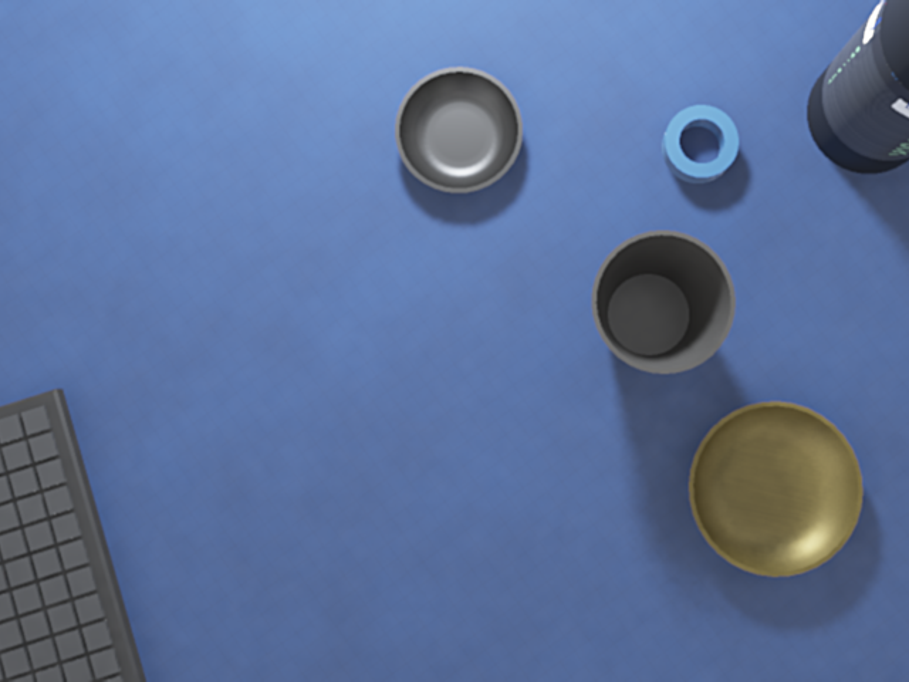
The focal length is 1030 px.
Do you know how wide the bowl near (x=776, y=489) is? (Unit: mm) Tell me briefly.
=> 116 mm wide.
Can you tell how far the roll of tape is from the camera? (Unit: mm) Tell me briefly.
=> 722 mm or so.
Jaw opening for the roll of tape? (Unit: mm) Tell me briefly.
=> Around 55 mm, I'd say.
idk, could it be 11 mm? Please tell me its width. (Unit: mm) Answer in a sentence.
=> I'd say 55 mm.
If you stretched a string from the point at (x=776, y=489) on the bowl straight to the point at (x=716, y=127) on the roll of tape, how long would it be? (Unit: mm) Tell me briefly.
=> About 256 mm, straight-line.
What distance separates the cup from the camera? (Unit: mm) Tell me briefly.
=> Estimated at 723 mm.
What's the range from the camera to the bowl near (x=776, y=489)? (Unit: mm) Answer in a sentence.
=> It's 713 mm away.
